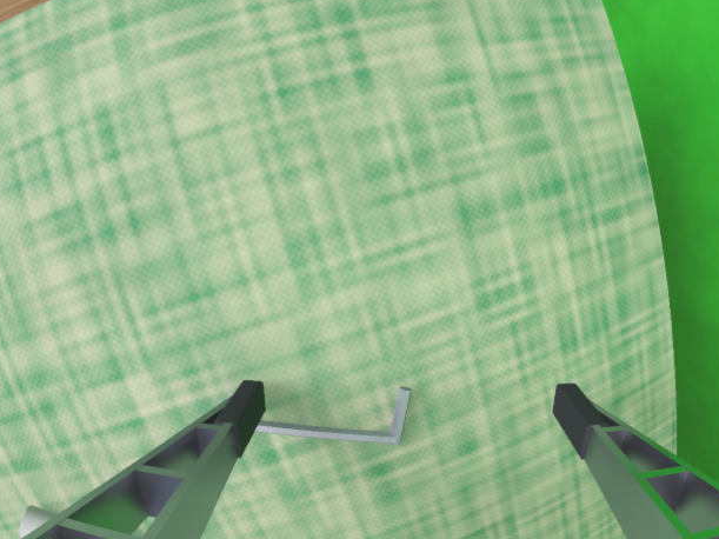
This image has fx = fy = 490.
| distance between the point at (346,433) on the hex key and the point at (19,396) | 4.3 in. |
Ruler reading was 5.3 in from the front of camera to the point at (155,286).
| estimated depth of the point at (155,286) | 5.3 in. |
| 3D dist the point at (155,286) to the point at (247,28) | 3.2 in. |
